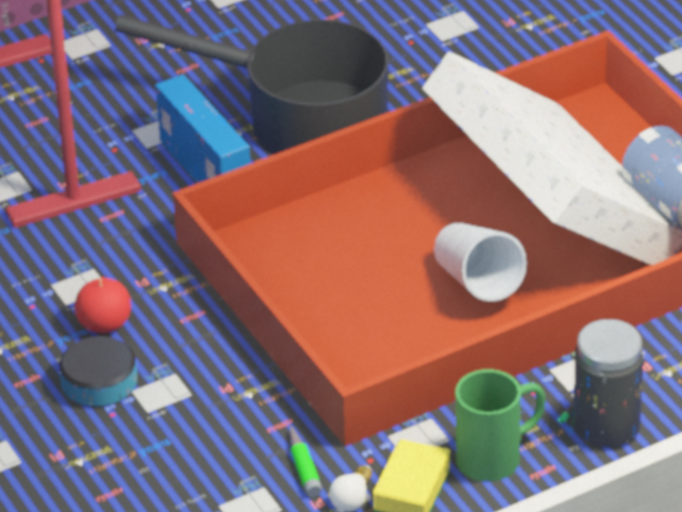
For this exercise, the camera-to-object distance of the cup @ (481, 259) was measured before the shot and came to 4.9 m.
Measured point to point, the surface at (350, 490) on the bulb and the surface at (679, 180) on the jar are 0.73 m apart.
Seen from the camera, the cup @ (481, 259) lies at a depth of 4.9 m.
